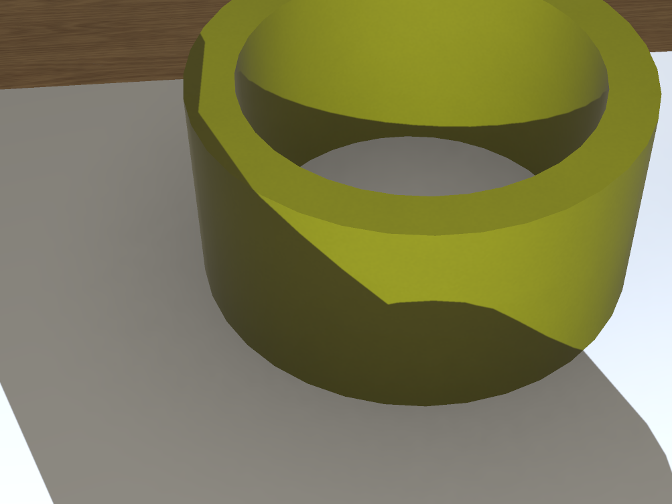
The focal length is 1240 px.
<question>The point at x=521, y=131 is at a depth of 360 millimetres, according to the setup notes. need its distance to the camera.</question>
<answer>360 millimetres</answer>
